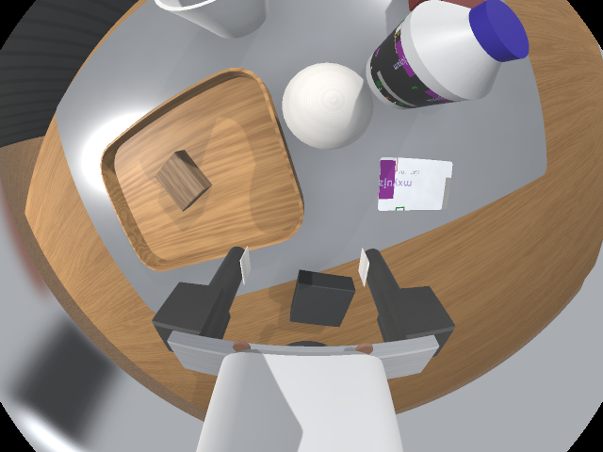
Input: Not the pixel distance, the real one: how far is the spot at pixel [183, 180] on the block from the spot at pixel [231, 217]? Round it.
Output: The distance is about 6cm.
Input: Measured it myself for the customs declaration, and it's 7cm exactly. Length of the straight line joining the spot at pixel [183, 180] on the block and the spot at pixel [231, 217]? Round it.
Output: 7cm, going by the figure you gave.
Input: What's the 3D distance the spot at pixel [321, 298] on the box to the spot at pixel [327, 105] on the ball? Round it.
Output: I get 21cm.
